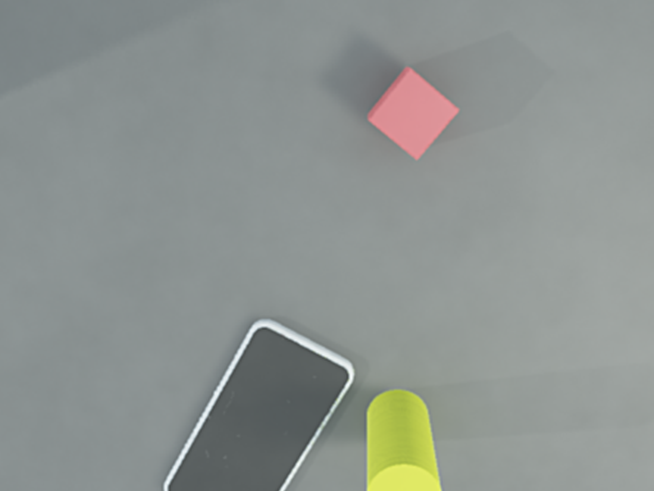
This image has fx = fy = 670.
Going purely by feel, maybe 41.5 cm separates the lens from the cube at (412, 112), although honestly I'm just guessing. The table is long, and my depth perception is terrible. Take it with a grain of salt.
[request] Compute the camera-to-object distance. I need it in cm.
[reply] 35.6
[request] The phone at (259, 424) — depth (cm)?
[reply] 44.2
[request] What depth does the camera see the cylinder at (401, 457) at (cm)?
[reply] 36.5
